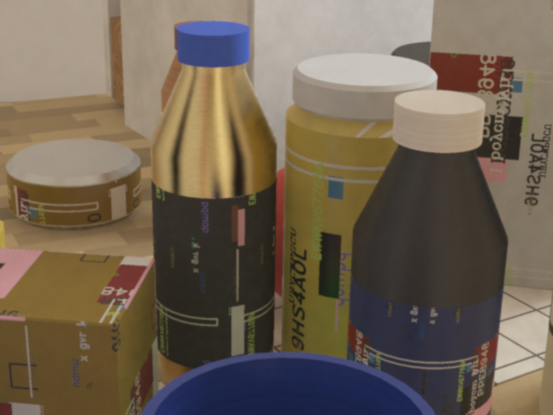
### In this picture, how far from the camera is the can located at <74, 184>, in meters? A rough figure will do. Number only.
0.63

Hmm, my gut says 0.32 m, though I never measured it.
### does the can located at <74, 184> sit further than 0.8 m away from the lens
nope

